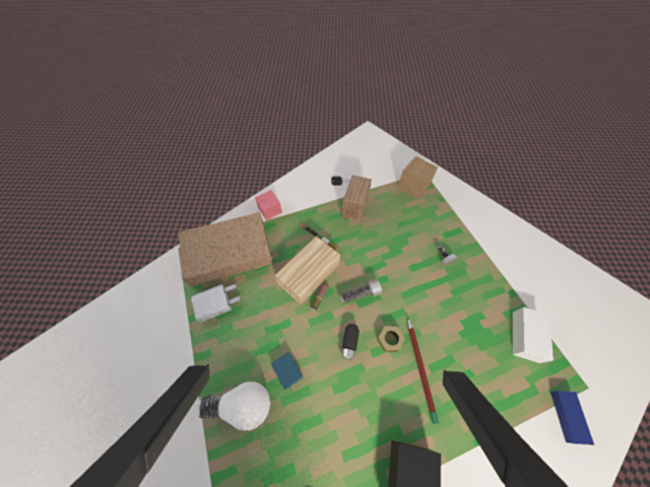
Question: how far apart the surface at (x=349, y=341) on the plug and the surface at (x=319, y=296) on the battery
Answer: 8.1 cm.

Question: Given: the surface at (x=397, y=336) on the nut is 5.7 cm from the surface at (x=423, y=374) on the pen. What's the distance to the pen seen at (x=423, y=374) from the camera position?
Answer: 37.9 cm.

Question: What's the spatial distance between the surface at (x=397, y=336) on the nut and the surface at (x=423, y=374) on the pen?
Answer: 5.7 cm.

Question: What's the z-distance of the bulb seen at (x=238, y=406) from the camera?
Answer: 32.4 cm.

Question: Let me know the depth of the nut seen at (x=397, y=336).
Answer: 40.1 cm.

